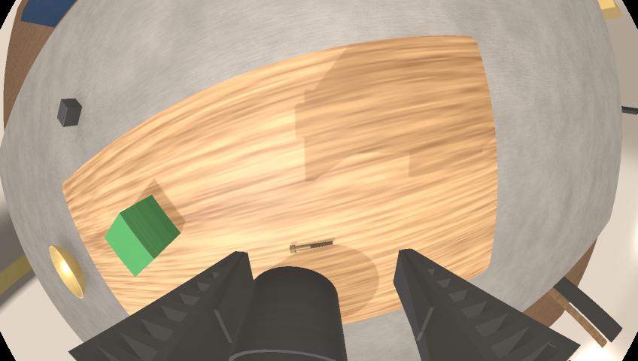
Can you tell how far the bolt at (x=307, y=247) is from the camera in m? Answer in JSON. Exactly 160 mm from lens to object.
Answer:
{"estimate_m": 0.16}
